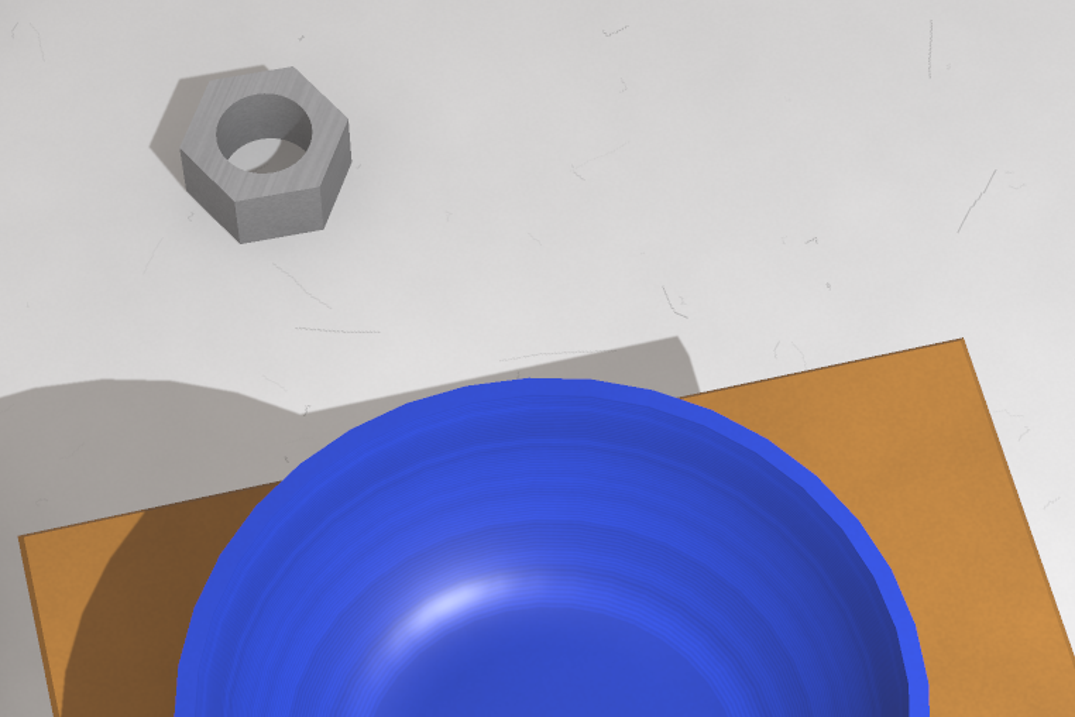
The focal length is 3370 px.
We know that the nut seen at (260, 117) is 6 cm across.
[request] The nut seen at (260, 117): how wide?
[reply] 6 cm
